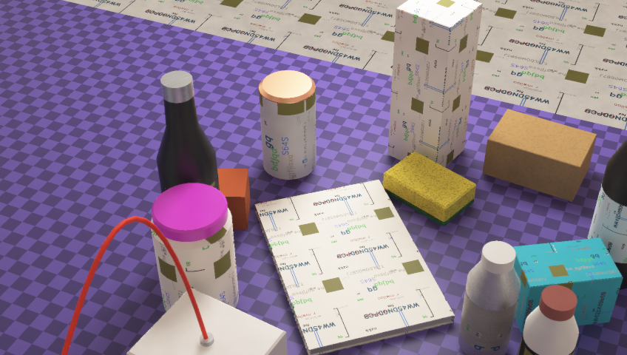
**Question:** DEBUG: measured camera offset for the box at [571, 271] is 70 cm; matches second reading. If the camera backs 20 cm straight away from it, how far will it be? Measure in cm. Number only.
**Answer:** 90

